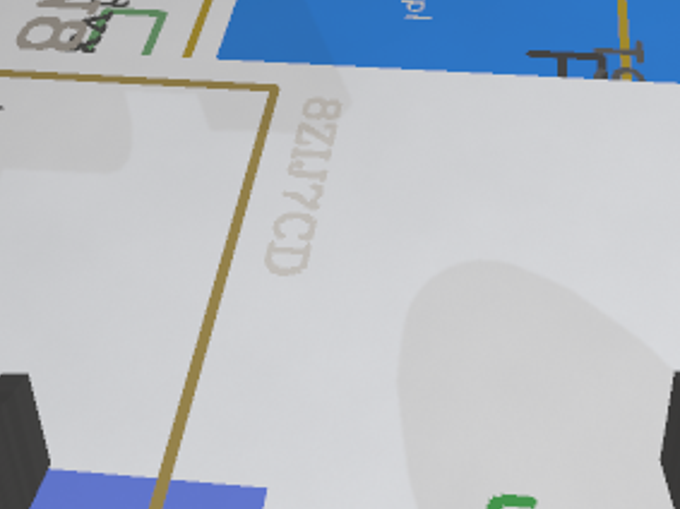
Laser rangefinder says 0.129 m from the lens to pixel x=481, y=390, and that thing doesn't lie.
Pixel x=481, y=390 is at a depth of 0.129 m.
